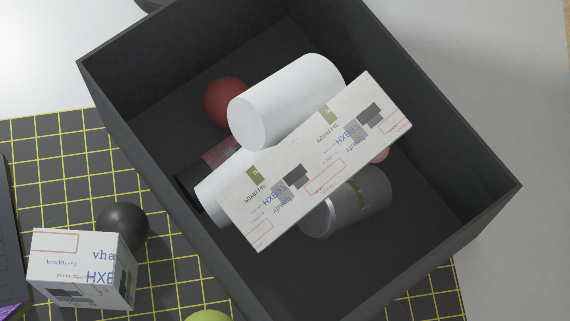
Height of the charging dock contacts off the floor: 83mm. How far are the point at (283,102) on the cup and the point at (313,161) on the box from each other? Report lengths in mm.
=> Roughly 72mm
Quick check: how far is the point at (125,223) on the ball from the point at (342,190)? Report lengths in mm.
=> Roughly 263mm
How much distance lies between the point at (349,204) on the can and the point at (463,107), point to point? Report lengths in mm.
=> Roughly 257mm
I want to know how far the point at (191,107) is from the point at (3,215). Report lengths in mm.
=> Roughly 277mm
